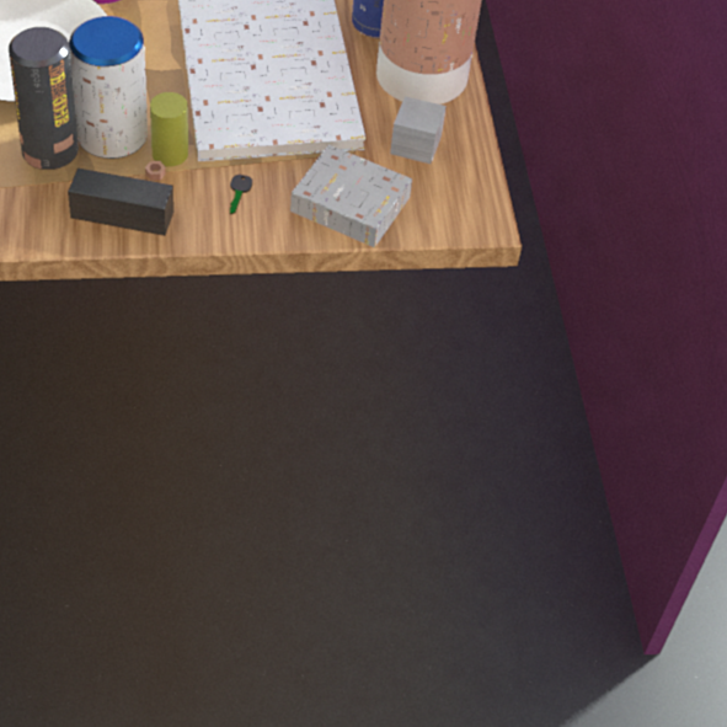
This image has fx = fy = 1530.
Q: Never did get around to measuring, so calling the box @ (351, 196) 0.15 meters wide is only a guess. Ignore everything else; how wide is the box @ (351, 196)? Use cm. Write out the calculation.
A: Depth ≈ 134.9 cm
Edges: (306, 175), (396, 214)
Span in pixels = √((396 - 306)² + (214 - 175)²) = 98 px
Real span = depth × span in pixels / focal length = 134.9 × 98 / 1530 = 8.6 cm
